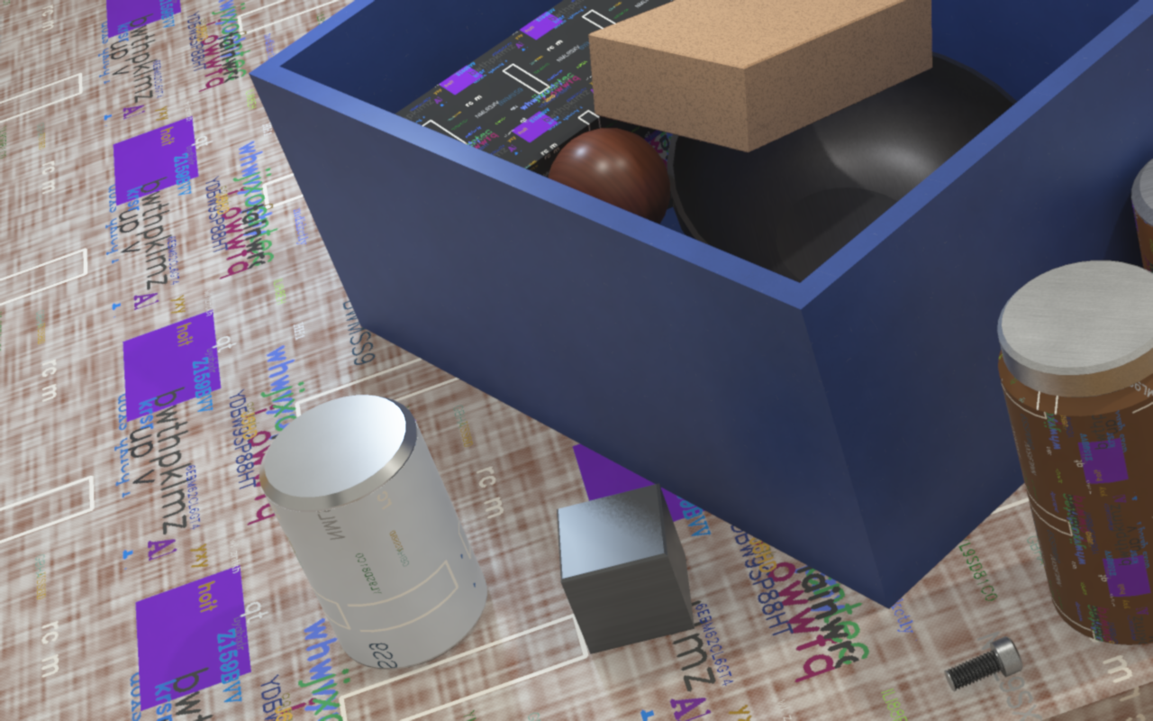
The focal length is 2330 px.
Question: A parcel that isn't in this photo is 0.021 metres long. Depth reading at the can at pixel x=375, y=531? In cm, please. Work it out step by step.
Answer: Physical size ≈ 12.6 cm
Edge pixels: (315, 408), (439, 655)
Size in the image = √((439 − 315)² + (655 − 408)²) = 276 px
Depth = focal length × physical size ÷ size in the image = 2330 × 12.6 ÷ 276 = 106.4 cm
